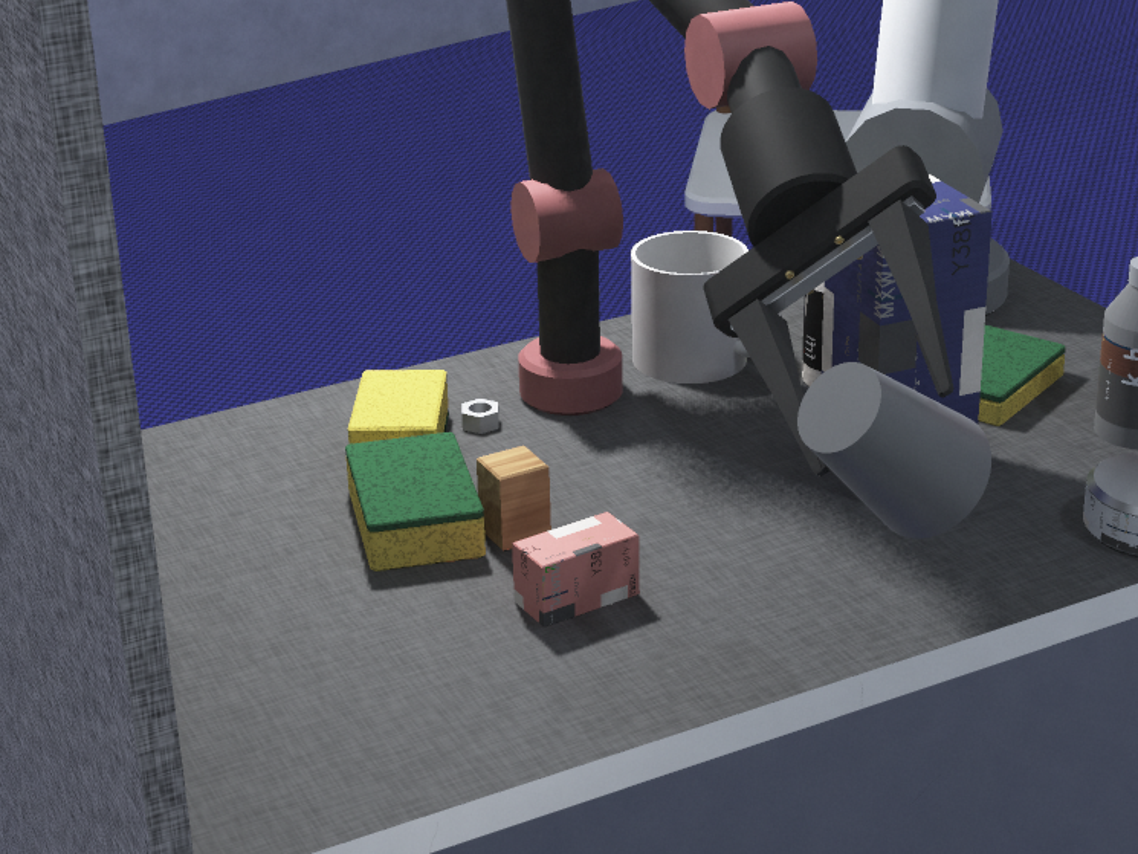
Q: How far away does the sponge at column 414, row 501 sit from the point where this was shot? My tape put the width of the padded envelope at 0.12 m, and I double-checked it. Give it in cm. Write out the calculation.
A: Physical size ≈ 7.7 cm
Endpoints: (354, 508), (475, 493)
Apparent size = √((475 - 354)² + (508 - 493)²) = 122 px
Focal length ≈ 2100 px
Distance from the camera = focal length × physical size / apparent size = 2100 × 7.7 / 122 = 132.5 cm
